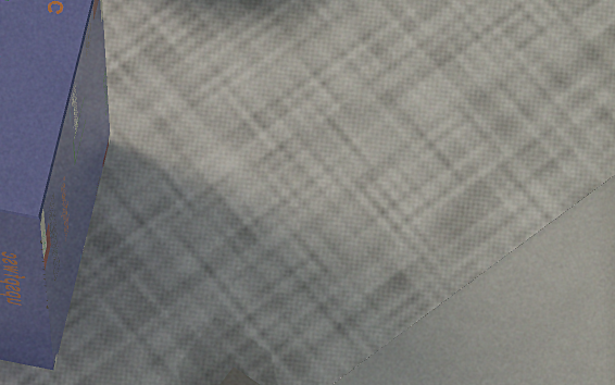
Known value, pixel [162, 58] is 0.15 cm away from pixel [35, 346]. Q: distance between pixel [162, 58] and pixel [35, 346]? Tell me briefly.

0.15 cm can't be right. It looks like about 0.15 m.

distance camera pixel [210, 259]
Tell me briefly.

Roughly 2.06 m.

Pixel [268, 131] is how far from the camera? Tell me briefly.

It's 2.09 m away.

